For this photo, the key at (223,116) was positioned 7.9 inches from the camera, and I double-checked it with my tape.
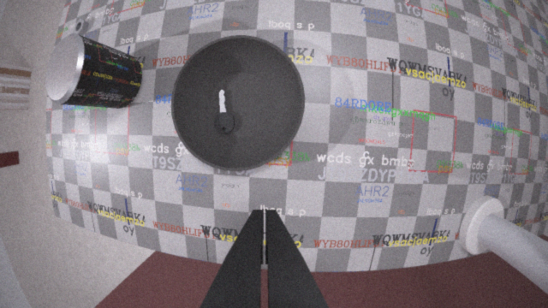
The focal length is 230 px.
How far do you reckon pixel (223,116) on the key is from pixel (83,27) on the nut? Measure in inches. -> 10 inches
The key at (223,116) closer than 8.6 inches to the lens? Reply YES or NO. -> YES
